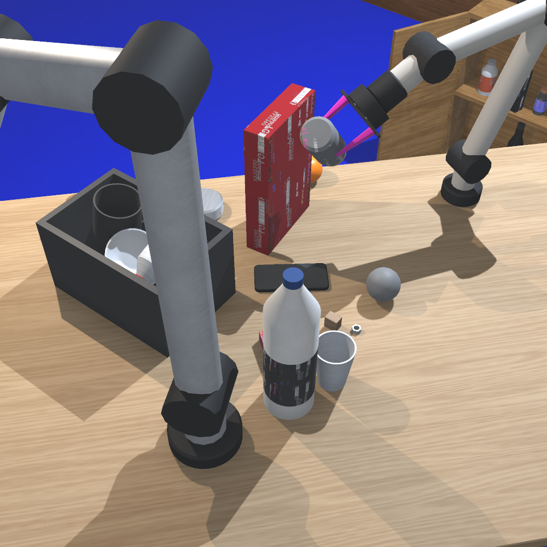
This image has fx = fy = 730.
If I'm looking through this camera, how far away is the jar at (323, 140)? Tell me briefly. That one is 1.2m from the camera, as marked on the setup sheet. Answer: Depth: 1.2m.
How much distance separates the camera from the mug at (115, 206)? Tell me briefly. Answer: The camera is 1.305m from the mug at (115, 206).
